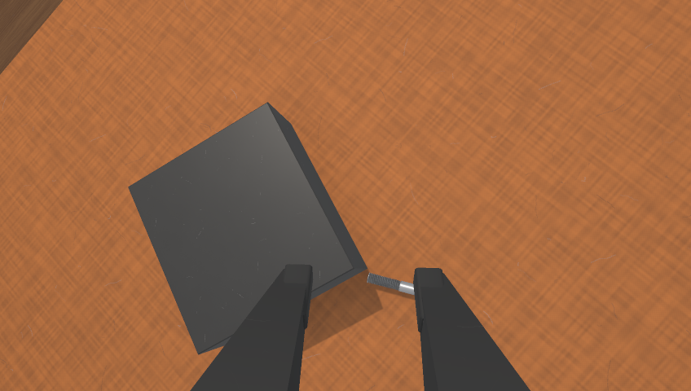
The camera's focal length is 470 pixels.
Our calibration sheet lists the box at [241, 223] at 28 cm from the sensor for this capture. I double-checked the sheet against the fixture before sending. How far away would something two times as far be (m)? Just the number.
0.56

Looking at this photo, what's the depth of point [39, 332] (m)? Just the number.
0.35

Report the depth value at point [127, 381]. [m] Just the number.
0.33

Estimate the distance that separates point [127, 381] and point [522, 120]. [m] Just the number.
0.321

